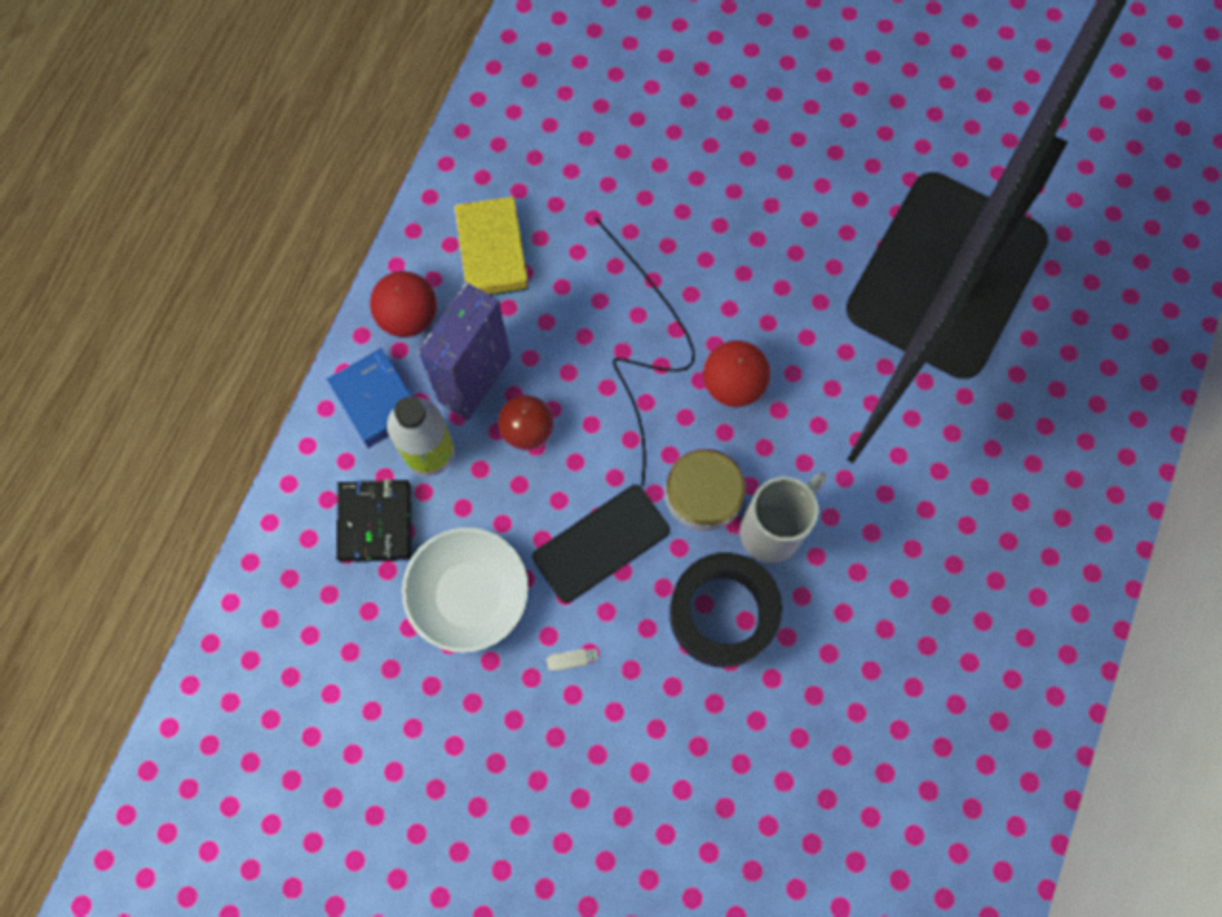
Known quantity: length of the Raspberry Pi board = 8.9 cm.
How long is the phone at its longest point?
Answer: roughly 14 cm
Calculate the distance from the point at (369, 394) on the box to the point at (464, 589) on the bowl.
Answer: roughly 24 cm
